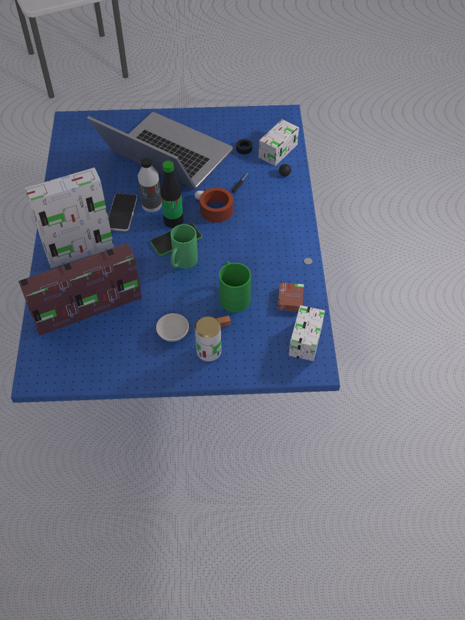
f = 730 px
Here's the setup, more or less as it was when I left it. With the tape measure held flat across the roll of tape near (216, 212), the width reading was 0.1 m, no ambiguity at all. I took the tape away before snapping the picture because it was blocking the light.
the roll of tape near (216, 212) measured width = 0.1 m.
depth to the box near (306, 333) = 1.9 m.
